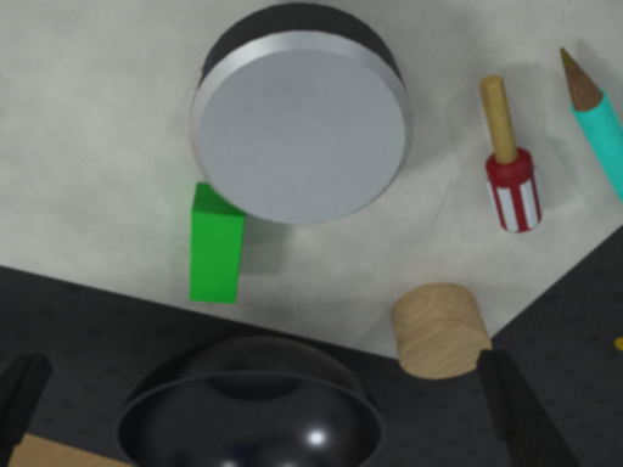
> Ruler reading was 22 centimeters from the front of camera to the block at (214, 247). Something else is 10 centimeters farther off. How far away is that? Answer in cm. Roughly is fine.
That comes to 32 centimeters.
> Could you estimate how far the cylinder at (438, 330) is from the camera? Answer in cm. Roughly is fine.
25 centimeters from the camera.
